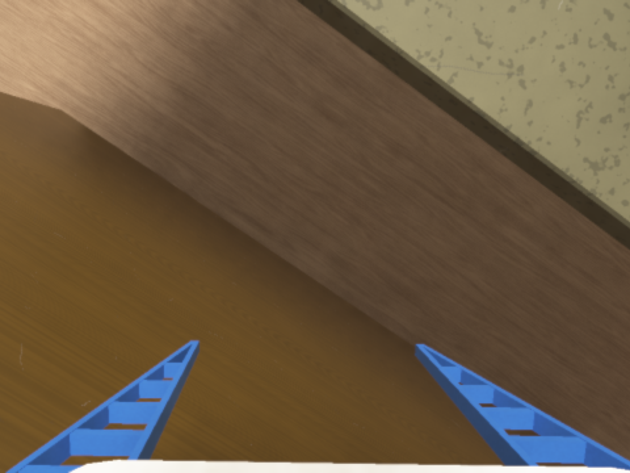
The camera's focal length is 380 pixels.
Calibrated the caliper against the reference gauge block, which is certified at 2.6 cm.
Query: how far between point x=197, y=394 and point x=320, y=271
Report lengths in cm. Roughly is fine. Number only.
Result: 70
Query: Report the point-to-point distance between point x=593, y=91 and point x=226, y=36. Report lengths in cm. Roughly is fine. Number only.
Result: 81
